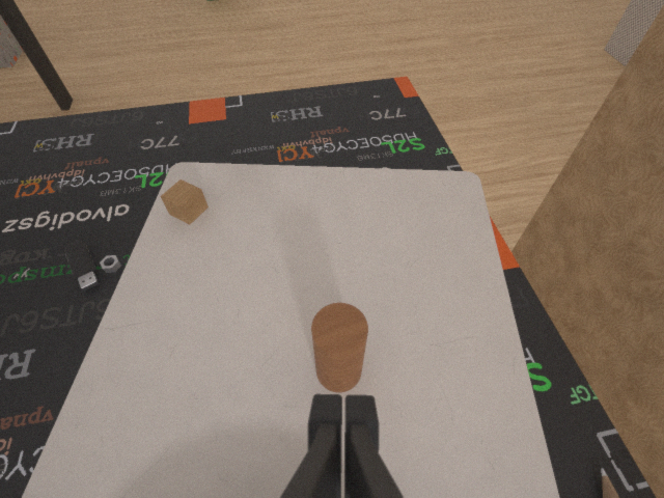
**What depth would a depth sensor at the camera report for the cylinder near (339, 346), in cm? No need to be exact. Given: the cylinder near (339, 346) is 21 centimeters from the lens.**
21

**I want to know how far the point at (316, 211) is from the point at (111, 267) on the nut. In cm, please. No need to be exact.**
18

